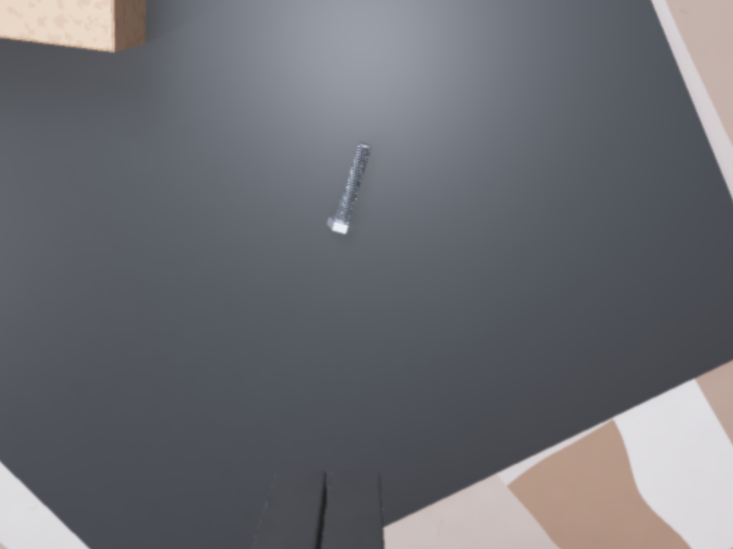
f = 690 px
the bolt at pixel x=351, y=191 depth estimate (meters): 0.28
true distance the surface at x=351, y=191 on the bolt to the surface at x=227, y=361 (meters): 0.1
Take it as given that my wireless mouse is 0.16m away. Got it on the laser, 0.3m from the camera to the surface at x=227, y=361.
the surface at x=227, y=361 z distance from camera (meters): 0.3
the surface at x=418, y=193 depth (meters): 0.27
